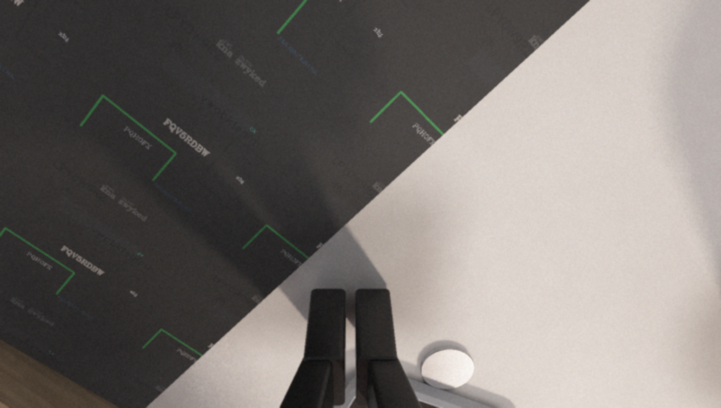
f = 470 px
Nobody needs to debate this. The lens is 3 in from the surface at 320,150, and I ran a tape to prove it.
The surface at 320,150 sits 3 in from the camera.
